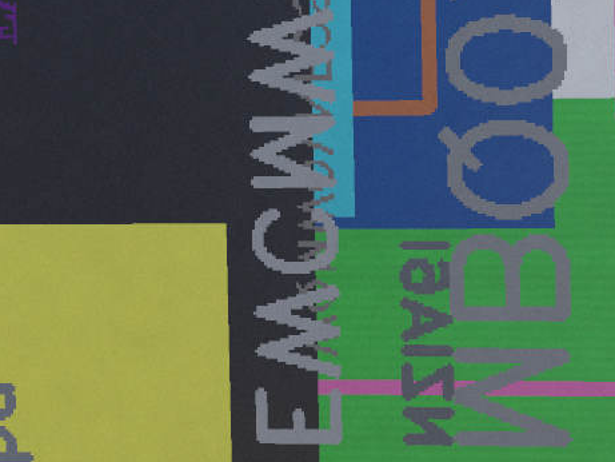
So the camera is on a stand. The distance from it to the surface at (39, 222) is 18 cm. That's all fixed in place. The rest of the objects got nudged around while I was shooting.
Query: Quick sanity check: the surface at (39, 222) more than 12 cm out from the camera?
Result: yes
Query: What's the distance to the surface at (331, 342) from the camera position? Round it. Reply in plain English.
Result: The depth is 18 cm.
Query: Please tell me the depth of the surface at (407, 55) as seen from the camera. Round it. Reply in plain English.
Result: That's 18 cm.
